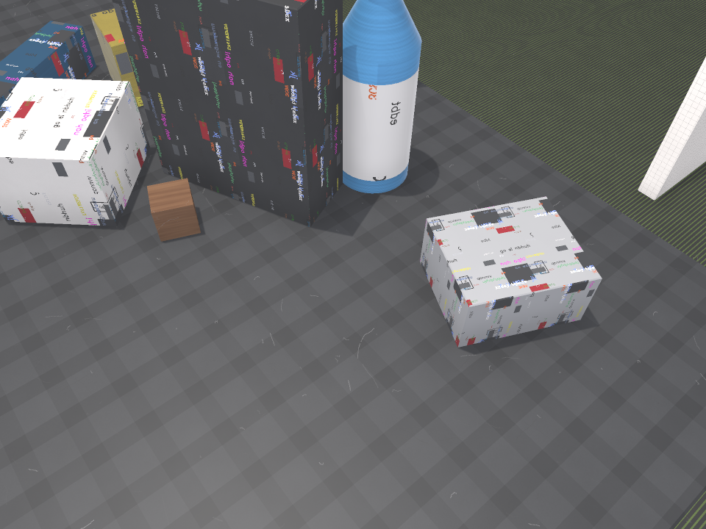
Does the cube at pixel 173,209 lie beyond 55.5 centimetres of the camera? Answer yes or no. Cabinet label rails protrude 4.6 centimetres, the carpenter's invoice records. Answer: no
